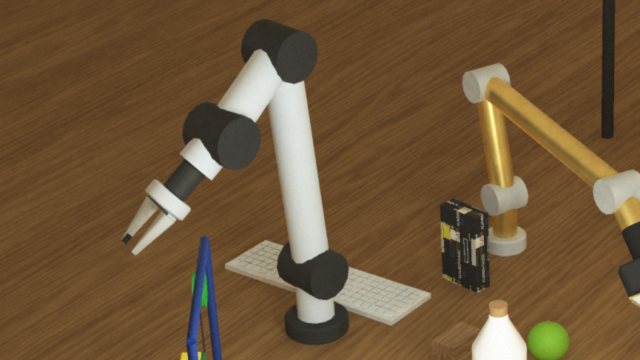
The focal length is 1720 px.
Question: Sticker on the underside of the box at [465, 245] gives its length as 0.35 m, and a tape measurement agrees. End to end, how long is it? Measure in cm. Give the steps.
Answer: Real size = 35.0 cm, as given
So the length is 35.0 cm.
